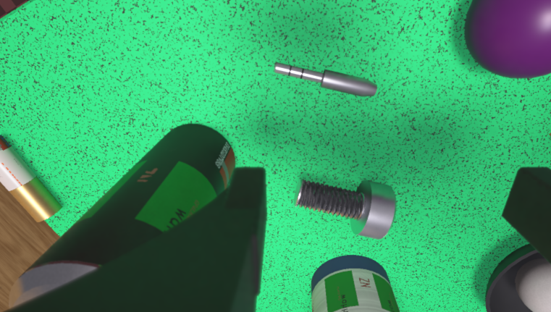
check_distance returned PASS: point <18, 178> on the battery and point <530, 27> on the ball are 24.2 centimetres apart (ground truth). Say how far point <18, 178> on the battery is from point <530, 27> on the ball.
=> 24.2 centimetres
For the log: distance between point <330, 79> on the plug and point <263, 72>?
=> Approx. 3.3 centimetres
